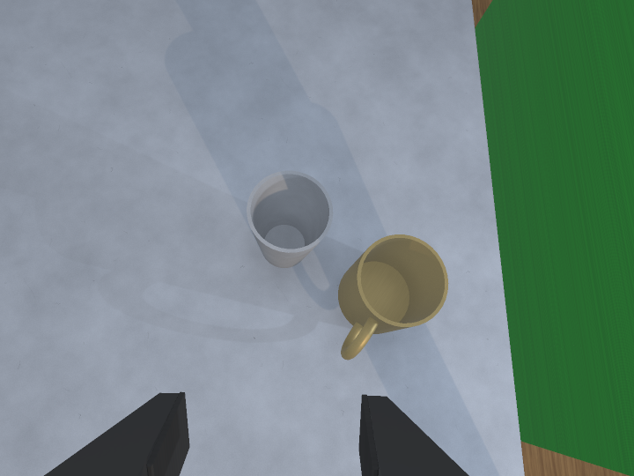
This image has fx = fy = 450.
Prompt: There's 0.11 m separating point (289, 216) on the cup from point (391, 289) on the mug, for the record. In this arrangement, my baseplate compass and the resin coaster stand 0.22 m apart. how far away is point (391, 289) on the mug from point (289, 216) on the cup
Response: 0.11 m

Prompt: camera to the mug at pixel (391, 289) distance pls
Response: about 0.39 m

